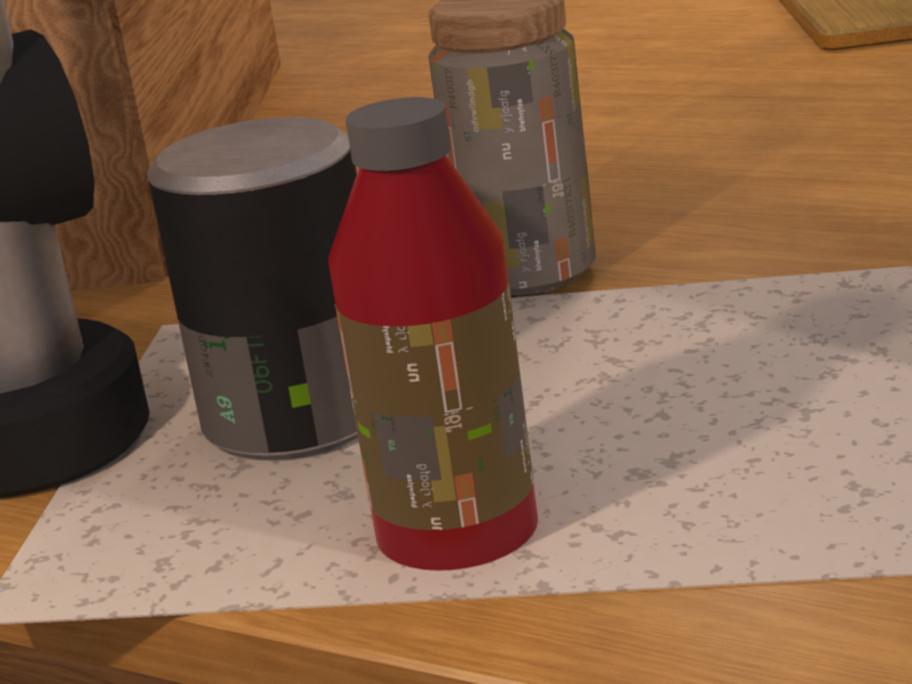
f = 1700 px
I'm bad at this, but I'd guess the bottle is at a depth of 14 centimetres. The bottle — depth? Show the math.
Physical size: about 14.8 cm
Endpoints: (395, 99), (458, 568)
Apparent size = sqrt((458 - 395)^2 + (568 - 99)^2) = 473 px
Depth = focal length * physical size / apparent size = 1700 * 14.8 / 473 = 53.2 cm
